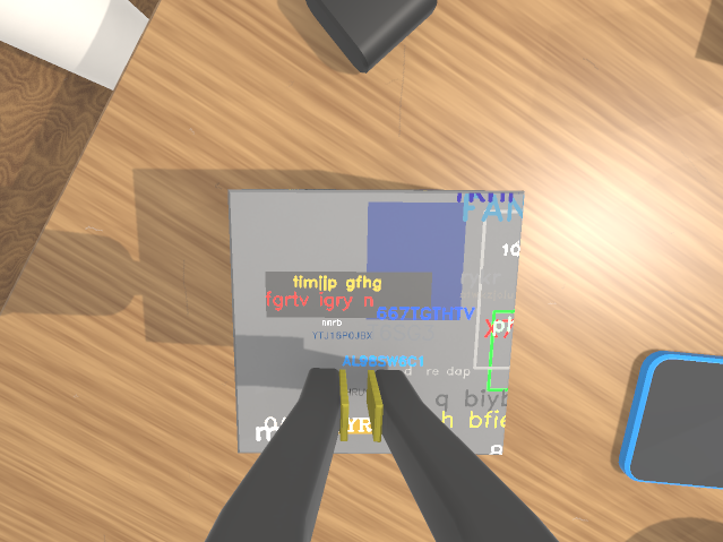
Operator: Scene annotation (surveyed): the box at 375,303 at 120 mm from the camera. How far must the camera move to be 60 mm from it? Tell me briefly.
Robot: That would be 60 mm.
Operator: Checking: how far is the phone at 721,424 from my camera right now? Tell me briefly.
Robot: That's 222 mm.
